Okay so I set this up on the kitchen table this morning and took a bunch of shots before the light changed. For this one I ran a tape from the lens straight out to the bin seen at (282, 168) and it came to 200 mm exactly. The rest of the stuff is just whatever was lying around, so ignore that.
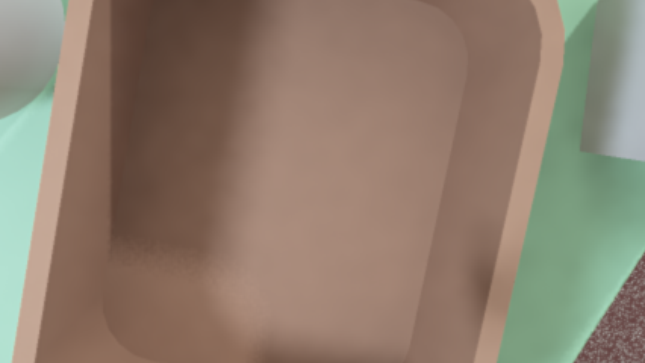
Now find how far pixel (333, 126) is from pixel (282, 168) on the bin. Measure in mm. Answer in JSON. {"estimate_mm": 21}
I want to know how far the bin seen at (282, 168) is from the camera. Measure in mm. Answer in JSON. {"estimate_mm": 200}
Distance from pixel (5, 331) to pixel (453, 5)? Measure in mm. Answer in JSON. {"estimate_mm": 175}
